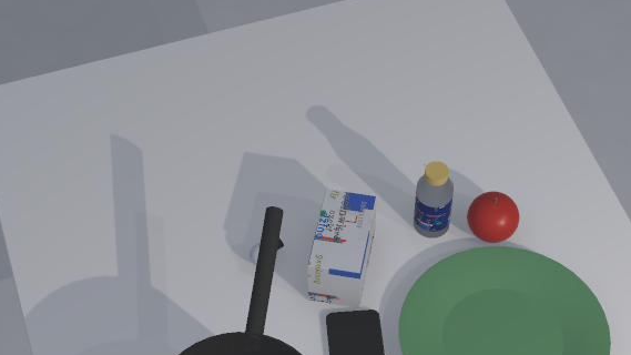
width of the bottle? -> around 0.05 m
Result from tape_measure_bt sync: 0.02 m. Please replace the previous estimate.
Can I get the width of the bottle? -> 0.02 m
